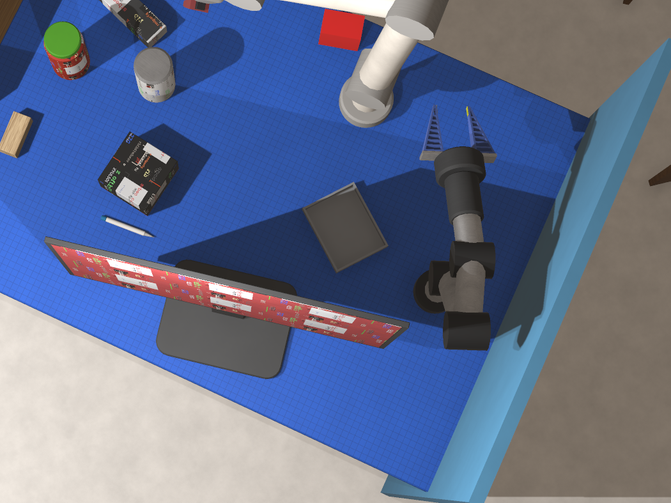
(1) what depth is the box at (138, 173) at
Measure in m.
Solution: 2.37
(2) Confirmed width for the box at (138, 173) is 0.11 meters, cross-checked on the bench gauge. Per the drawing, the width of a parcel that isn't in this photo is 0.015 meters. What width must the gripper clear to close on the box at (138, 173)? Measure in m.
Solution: 0.11
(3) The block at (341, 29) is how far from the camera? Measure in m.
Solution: 2.5
